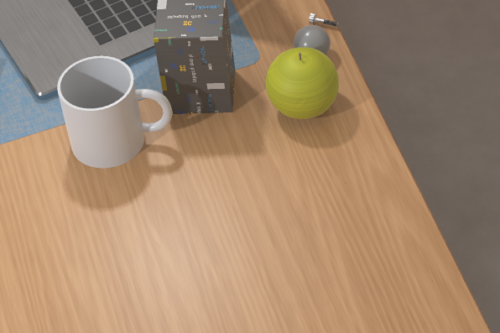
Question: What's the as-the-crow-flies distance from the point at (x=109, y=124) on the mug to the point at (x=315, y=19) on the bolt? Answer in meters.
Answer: Straight line: 0.31 meters.

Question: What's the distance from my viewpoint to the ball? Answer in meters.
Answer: 1.9 meters or so.

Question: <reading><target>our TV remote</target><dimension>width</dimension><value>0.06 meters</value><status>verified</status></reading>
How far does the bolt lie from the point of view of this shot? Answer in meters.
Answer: The camera is 1.97 meters from the bolt.

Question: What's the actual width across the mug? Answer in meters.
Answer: My estimate is 0.12 meters.

